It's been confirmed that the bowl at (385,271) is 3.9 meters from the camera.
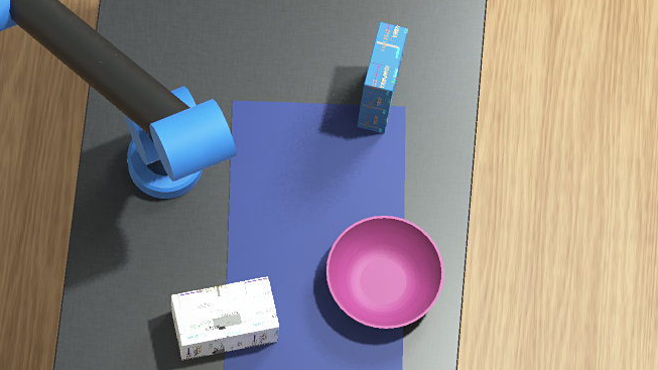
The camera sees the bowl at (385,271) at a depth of 3.9 meters.
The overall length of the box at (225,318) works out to 0.13 meters.
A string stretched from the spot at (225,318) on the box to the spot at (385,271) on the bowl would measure 0.23 meters.
